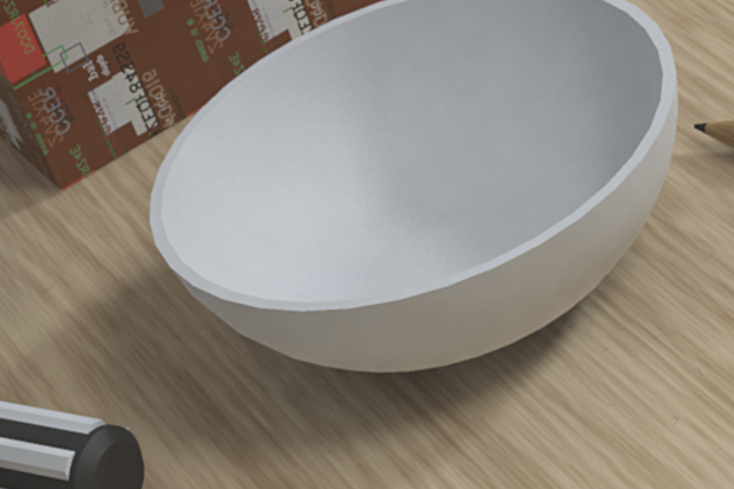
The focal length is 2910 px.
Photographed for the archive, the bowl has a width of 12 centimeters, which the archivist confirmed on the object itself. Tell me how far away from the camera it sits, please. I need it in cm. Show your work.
True size ≈ 12.0 cm (from the question)
Edges: (178, 276), (675, 83)
Apparent size = sqrt((675 - 178)^2 + (276 - 83)^2) = 533 px
Depth = focal length * true size / apparent size = 2910 * 12.0 / 533 = 65.5 cm
